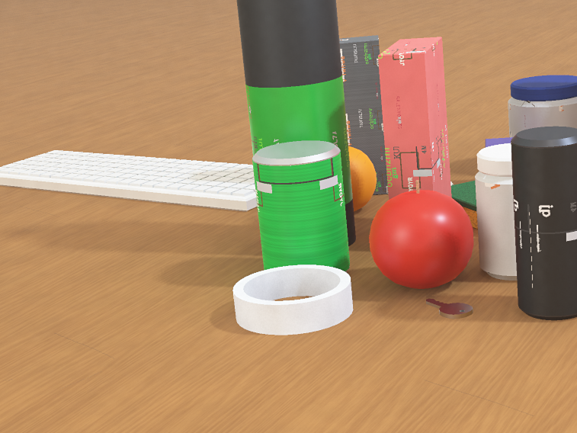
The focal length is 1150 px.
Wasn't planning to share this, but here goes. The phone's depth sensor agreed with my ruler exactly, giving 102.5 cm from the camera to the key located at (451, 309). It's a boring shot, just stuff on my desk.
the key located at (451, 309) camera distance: 102.5 cm
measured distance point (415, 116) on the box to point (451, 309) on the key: 23.2 cm
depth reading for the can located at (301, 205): 110.7 cm
